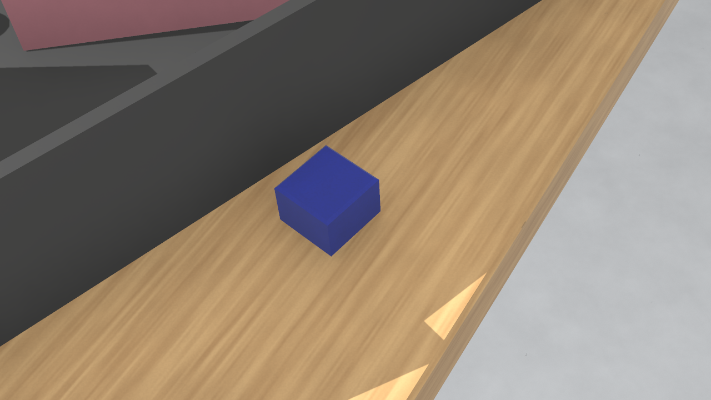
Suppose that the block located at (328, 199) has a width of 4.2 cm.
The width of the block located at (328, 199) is 4.2 cm.
